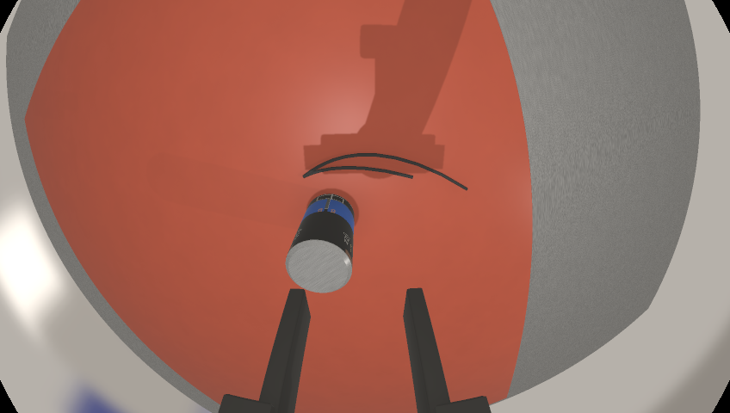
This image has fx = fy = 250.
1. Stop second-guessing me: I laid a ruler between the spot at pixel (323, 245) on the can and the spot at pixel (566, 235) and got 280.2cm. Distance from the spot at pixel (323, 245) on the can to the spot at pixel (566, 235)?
Using the given value, 280.2cm.
